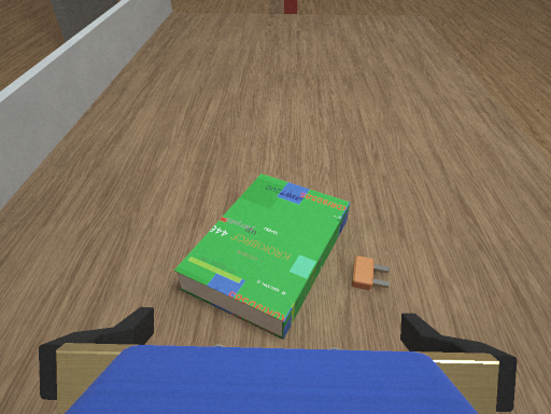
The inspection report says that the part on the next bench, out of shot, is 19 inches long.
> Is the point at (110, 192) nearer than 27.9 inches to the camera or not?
yes
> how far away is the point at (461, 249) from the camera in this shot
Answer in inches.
18.9 inches
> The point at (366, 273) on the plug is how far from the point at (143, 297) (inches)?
10.2 inches
